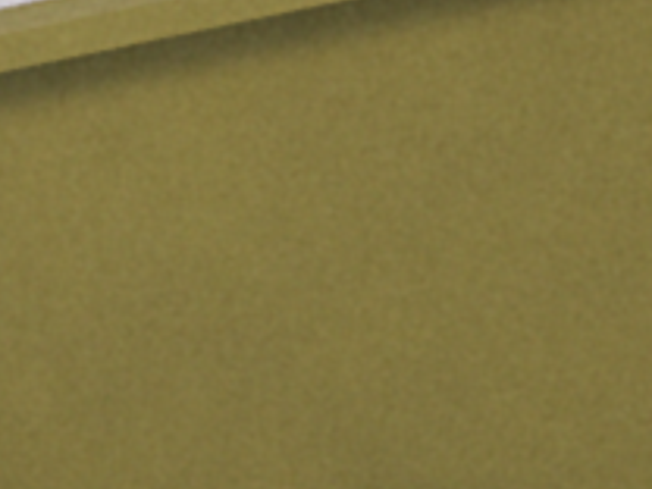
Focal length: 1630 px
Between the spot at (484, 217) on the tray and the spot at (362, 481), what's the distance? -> 57mm
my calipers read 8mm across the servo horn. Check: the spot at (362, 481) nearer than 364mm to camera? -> yes
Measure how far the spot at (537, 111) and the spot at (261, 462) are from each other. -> 83mm
